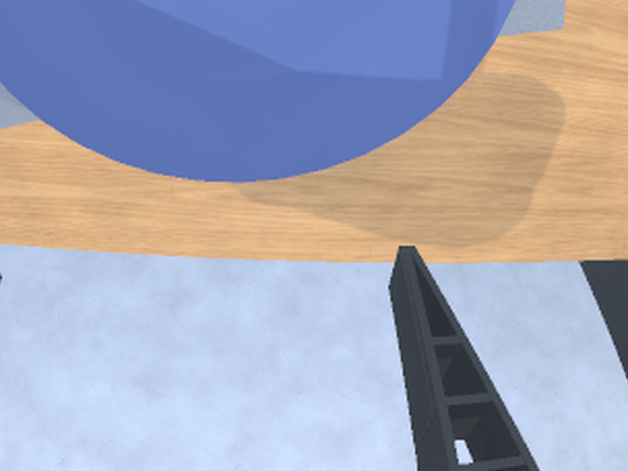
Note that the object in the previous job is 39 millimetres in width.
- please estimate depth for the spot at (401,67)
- Roughly 207 millimetres.
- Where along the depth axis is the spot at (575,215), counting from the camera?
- Roughly 306 millimetres.
